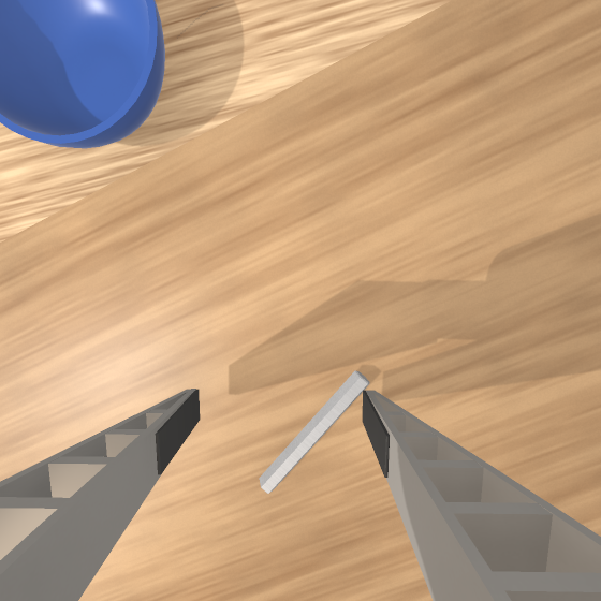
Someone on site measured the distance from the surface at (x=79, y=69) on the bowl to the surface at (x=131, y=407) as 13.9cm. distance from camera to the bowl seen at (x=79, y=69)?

Approximately 9.8cm.

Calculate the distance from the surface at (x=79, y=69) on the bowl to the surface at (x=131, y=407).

13.9cm.

